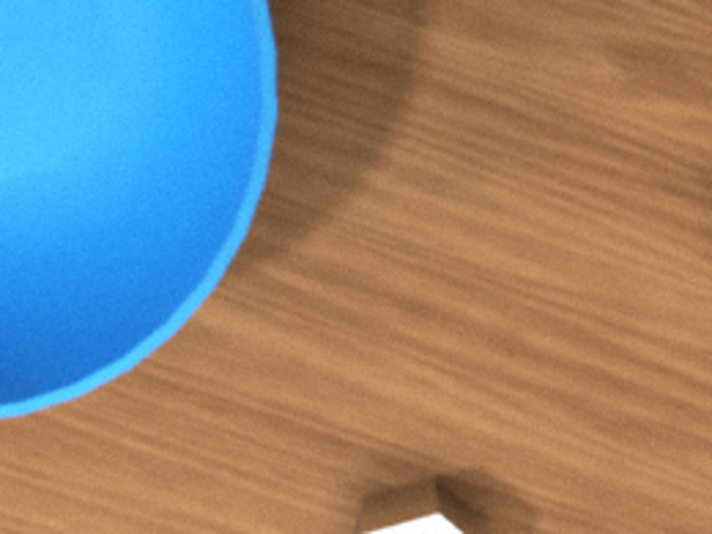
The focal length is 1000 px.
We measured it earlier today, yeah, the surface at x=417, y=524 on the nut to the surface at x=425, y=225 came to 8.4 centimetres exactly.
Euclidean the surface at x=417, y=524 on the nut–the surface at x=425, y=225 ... 8.4 centimetres
